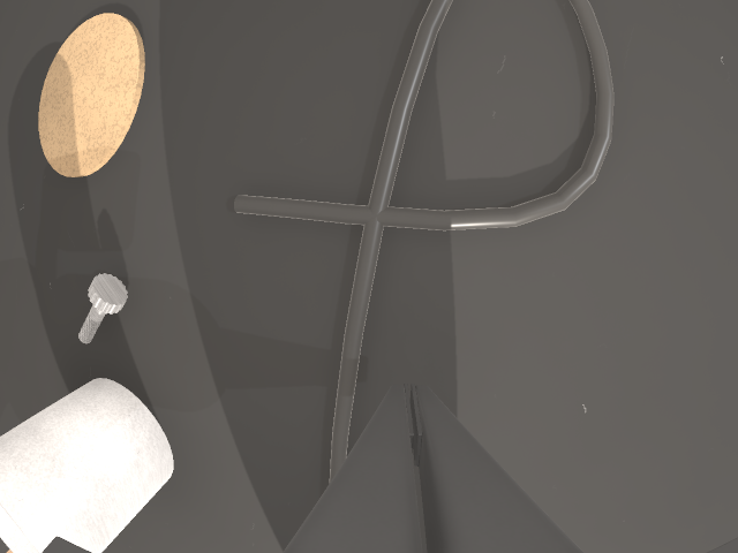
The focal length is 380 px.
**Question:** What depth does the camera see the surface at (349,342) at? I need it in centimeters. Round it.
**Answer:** 14 centimeters

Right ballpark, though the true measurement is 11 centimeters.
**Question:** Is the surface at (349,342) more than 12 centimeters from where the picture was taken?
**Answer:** No

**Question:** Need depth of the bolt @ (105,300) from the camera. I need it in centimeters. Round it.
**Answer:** 12 centimeters

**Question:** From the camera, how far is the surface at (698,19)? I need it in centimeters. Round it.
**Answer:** 7 centimeters

